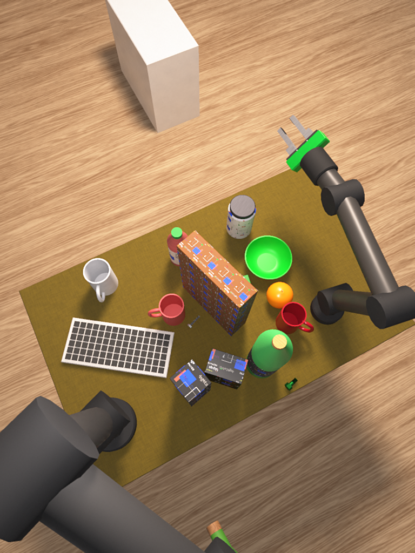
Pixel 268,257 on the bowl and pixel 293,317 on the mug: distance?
about 203 mm
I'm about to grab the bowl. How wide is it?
about 142 mm
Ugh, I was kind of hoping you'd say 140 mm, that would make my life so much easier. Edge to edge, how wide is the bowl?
about 142 mm
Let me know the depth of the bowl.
about 1282 mm
